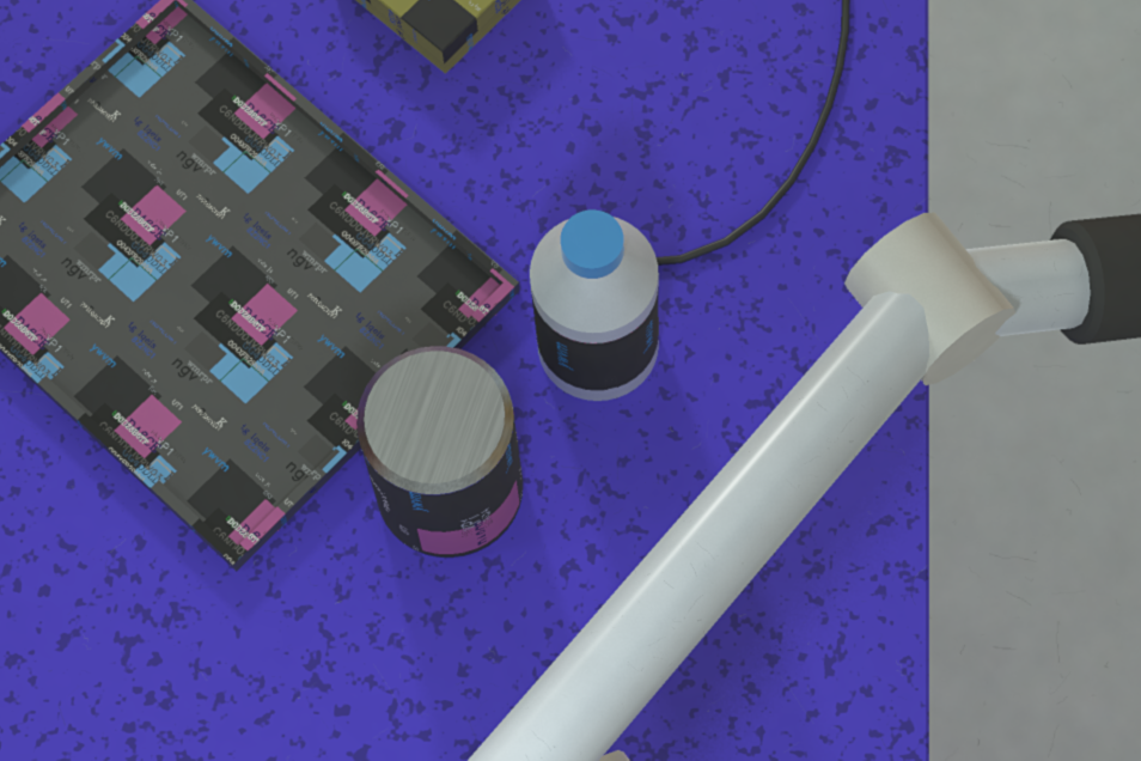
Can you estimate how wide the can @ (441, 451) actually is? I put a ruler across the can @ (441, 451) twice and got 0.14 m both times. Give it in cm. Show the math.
Physical span: about 14.0 cm (given)
There's nothing to calculate: the width is 14.0 cm.
